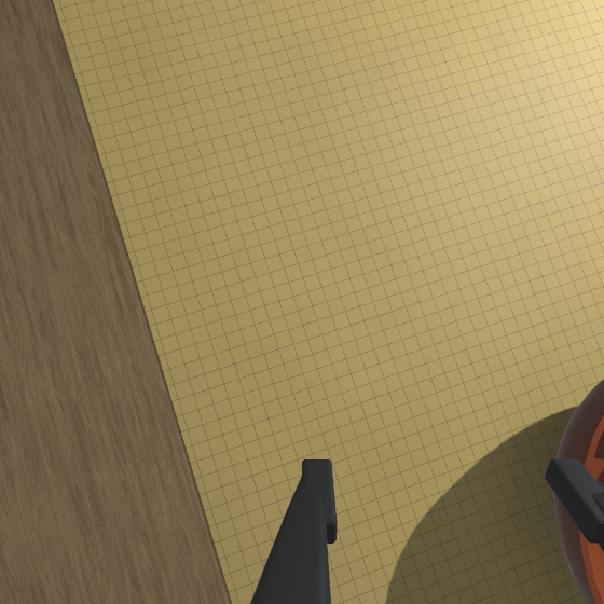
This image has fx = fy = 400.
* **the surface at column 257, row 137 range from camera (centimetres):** 24.3
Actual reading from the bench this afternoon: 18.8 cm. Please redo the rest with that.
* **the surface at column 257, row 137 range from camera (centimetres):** 18.8
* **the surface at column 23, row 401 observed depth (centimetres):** 62.3
